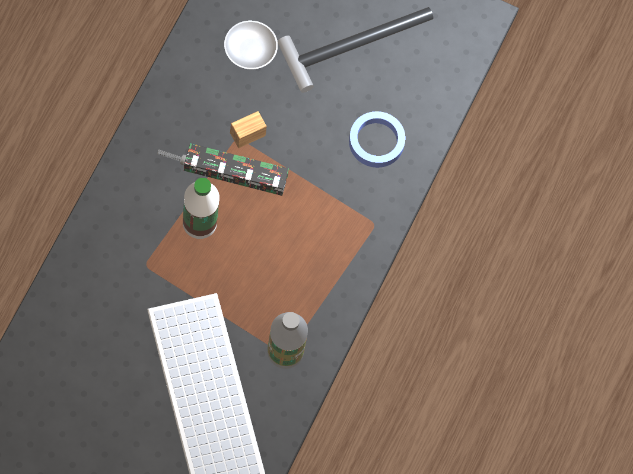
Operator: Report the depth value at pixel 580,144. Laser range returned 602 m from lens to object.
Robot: It looks closer to 602 centimeters, so I'd double-check that 602 m.
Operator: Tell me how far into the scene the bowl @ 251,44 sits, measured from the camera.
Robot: ~516 centimeters
